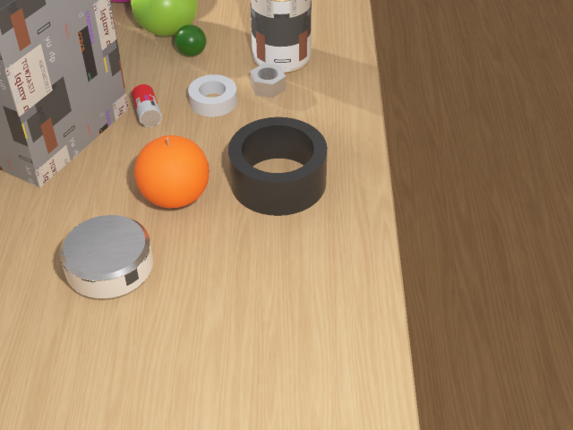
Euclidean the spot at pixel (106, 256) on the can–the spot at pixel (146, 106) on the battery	0.24m
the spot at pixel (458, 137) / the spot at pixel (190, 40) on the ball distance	1.07m
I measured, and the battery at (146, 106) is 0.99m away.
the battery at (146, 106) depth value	0.99m
